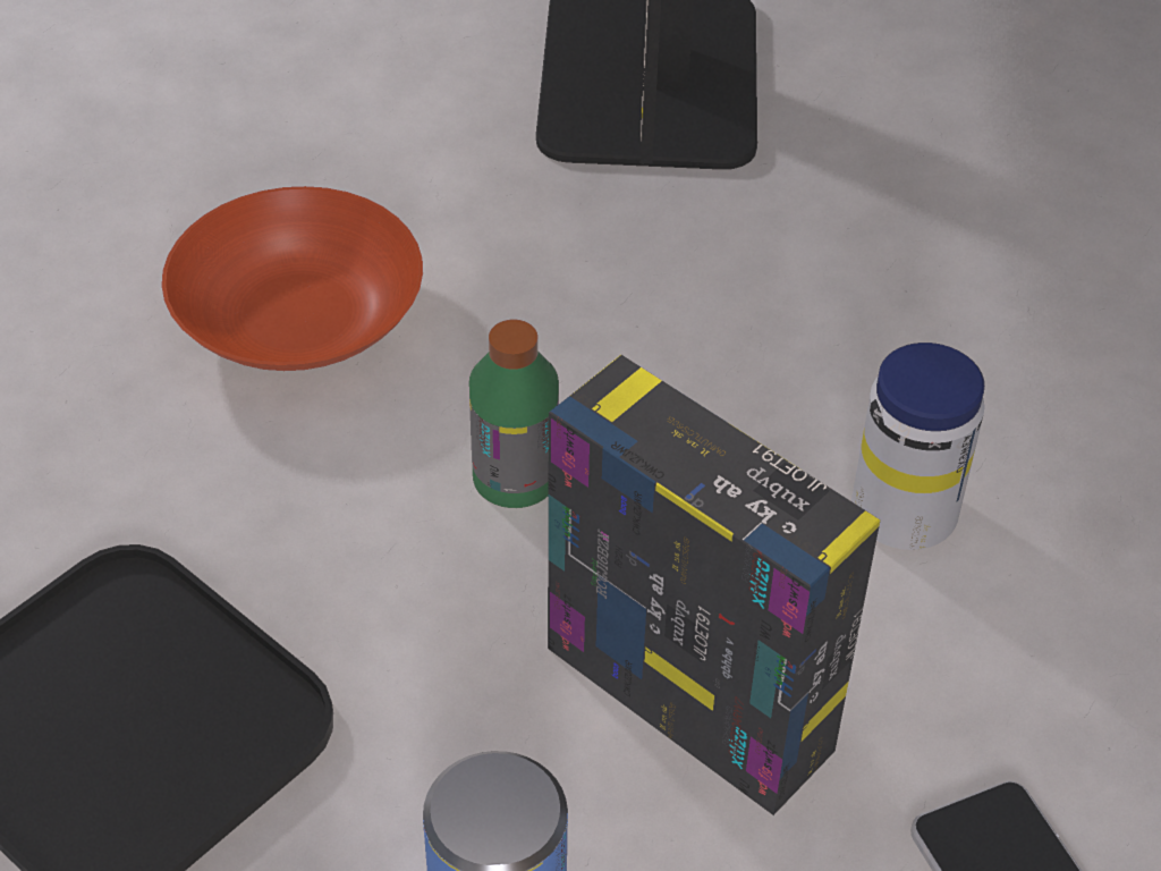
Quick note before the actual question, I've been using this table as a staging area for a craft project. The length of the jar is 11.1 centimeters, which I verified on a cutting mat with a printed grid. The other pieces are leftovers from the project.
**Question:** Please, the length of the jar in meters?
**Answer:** 0.111

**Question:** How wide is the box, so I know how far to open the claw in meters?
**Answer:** 0.16

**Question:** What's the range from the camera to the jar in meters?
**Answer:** 0.976

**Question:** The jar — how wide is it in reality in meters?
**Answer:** 0.054

